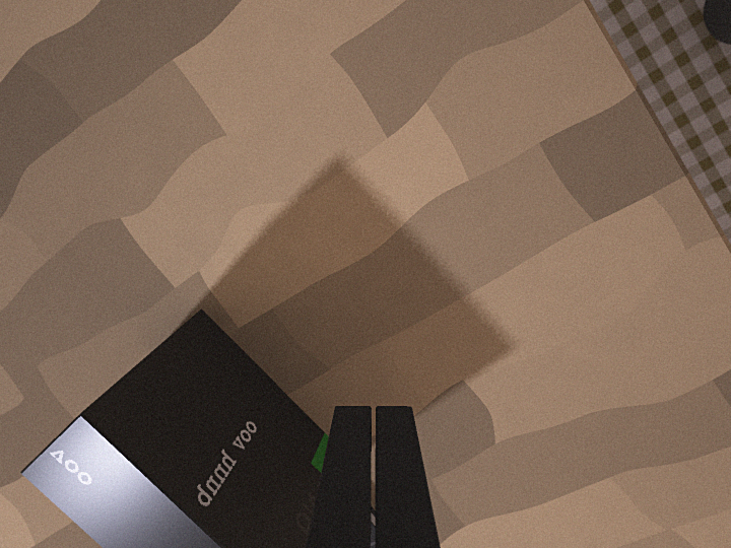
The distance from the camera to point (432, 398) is 286 millimetres.
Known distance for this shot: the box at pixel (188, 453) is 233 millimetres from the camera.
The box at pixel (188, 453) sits 233 millimetres from the camera.
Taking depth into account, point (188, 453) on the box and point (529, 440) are 158 millimetres apart.
